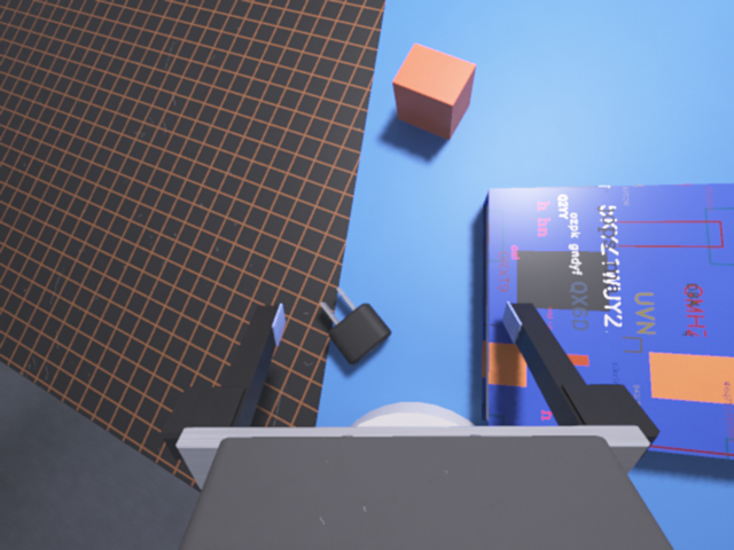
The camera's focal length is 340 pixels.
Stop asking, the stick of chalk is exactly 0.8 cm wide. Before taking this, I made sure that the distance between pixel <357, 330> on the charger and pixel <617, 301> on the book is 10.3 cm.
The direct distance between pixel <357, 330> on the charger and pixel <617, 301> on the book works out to 10.3 cm.
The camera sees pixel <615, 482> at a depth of 6.4 cm.
